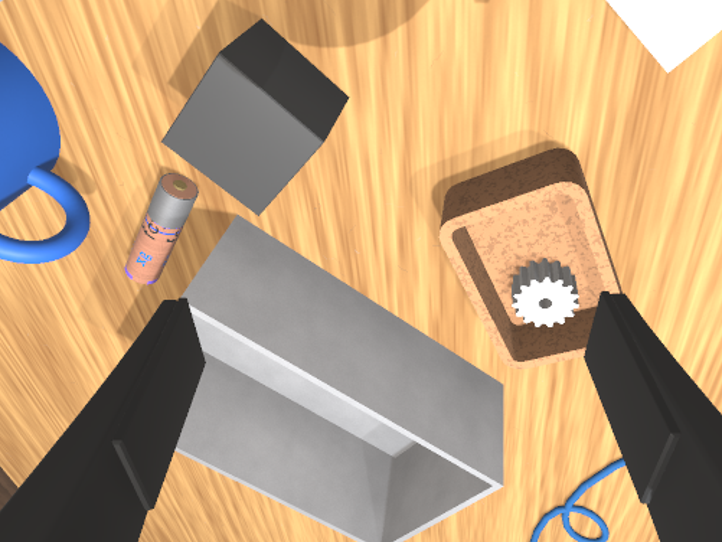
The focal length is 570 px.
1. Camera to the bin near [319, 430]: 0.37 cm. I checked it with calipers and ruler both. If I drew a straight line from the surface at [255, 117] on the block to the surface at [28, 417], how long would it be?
around 0.364 m
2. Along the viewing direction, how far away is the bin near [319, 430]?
Roughly 0.367 m. The 0.37 cm figure must have the wrong number or unit.
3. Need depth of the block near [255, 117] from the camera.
around 0.207 m
